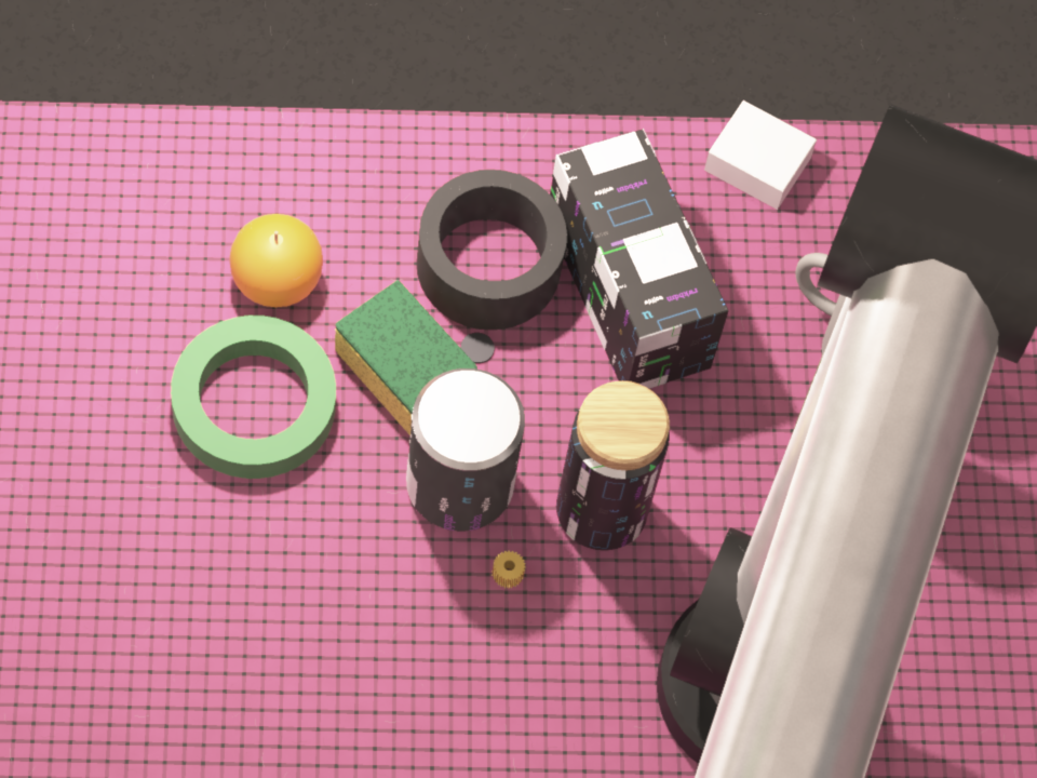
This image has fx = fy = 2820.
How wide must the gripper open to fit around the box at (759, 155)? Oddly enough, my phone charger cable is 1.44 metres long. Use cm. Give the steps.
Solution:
Depth ≈ 202.9 cm
Opposite edges: (721, 134), (798, 175)
Size in pixels = sqrt((798 - 721)^2 + (175 - 134)^2) = 87 px
Actual size = depth * size in pixels / focal length = 202.9 * 87 / 2820 = 6.3 cm
